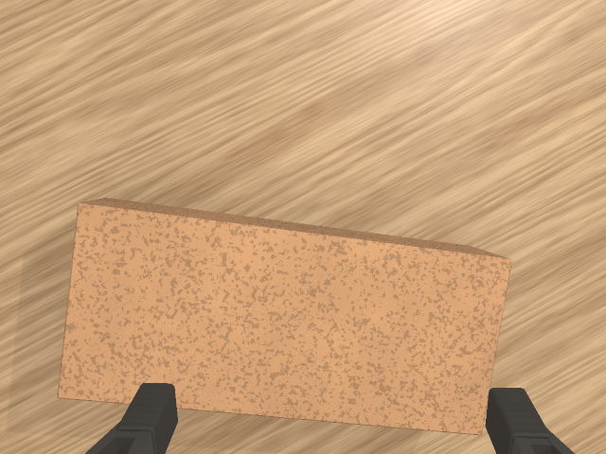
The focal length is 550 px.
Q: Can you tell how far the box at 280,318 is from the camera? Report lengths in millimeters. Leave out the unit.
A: 249
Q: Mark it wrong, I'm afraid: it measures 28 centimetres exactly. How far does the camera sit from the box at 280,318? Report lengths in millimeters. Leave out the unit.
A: 280
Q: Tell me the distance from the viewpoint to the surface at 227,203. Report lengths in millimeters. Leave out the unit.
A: 328
